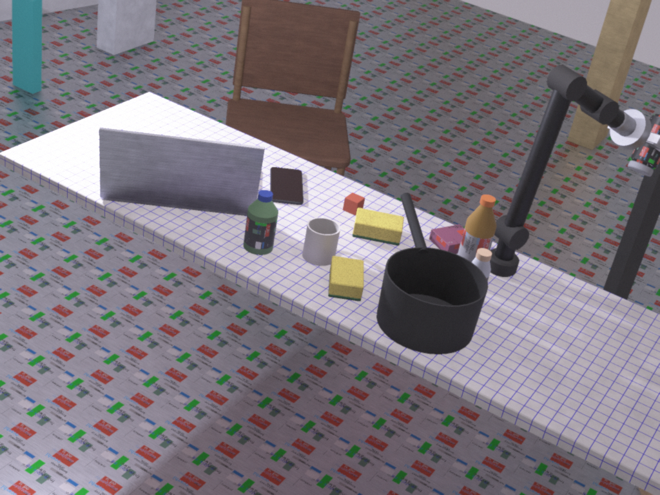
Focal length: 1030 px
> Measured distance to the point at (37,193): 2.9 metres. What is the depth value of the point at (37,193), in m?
2.9 metres
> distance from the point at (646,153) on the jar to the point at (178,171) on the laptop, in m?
around 0.76 metres
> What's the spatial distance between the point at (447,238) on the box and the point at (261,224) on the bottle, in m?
around 0.32 metres
